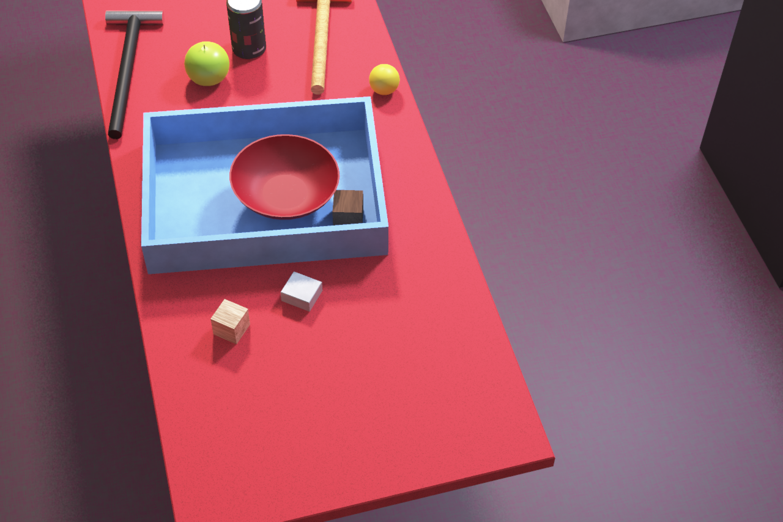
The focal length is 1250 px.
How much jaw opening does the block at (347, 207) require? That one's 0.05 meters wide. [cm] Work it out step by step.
Physical size = 5.0 cm, as given
No estimate is needed, so the answer is 5.0 cm.
